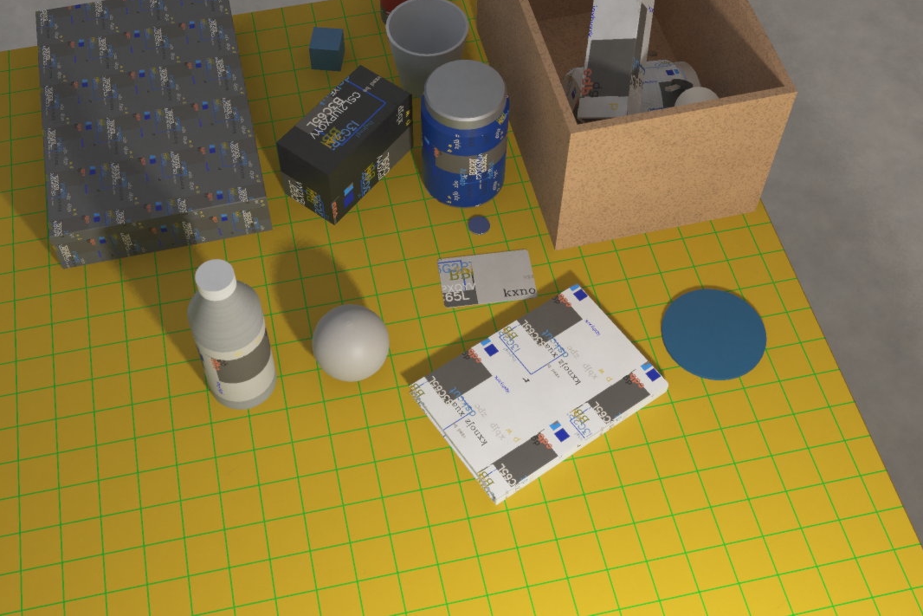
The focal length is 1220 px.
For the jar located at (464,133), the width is 0.077 meters.
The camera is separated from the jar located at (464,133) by 1.086 meters.
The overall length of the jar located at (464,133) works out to 0.143 meters.
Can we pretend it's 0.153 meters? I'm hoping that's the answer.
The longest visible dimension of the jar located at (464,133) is 0.143 meters.
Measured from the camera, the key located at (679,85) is 1.12 meters away.
